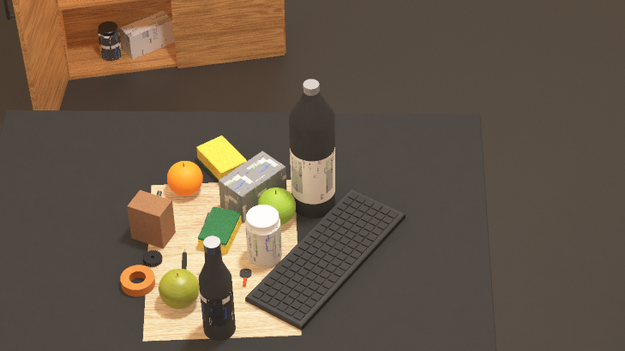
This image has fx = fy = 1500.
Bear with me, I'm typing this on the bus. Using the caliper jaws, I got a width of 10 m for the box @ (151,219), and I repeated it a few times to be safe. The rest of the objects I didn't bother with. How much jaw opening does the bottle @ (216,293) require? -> Roughly 6 centimeters.
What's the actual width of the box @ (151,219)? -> 10 m can't be right. It looks like about 10 centimeters.
